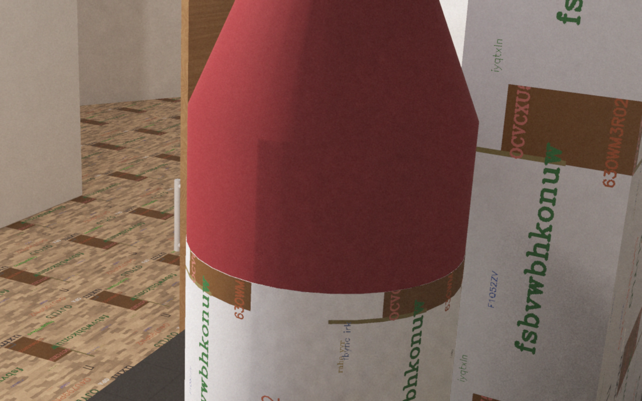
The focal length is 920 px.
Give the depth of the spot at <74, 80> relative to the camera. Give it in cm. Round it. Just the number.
258
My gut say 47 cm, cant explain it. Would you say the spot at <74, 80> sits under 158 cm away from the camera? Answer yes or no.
no
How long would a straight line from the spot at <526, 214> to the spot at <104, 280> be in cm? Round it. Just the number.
194
